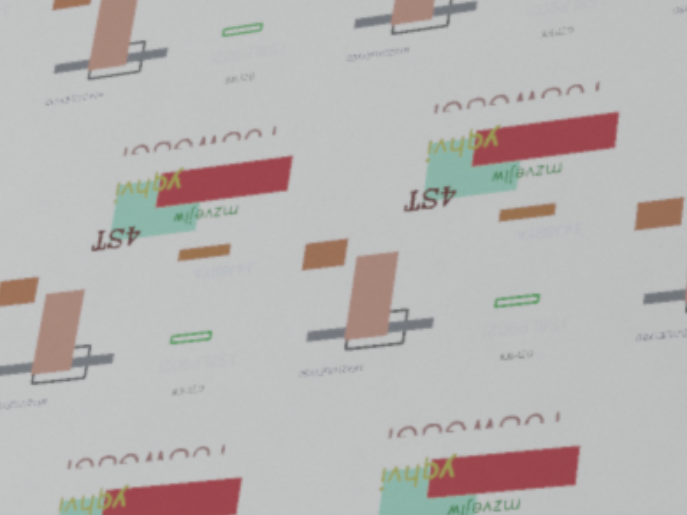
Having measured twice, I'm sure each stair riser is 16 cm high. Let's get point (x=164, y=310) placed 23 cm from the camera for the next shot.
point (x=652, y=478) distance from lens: 71 cm
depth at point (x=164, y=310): 77 cm
